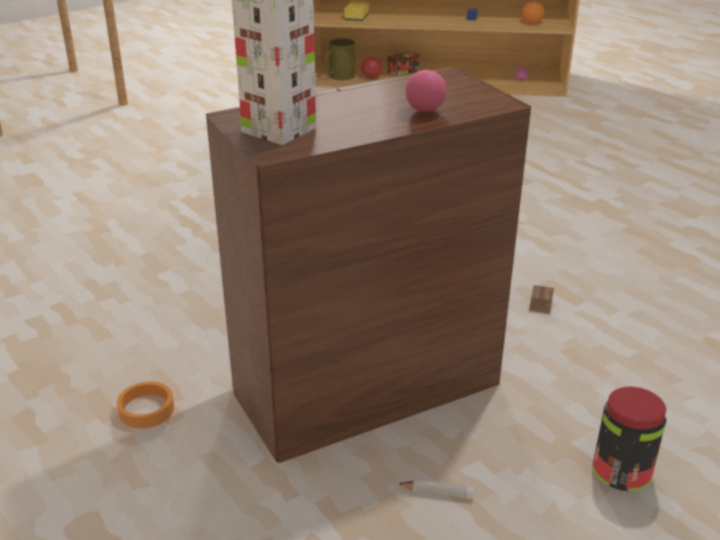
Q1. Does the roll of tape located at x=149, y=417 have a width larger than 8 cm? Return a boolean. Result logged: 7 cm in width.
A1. false

